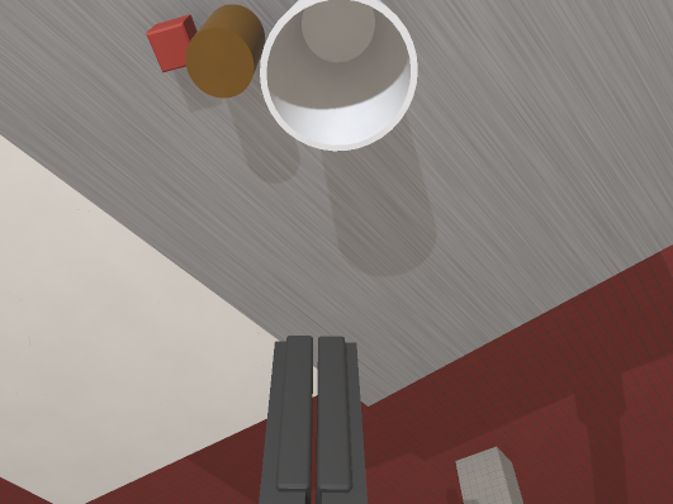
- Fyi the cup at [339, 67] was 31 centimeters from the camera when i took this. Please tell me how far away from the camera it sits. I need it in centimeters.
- Depth: 31 centimeters.
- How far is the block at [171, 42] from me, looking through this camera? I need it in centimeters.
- The camera is 29.1 centimeters from the block at [171, 42].
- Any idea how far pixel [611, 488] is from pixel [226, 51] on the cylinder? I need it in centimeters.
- 207.4 centimeters
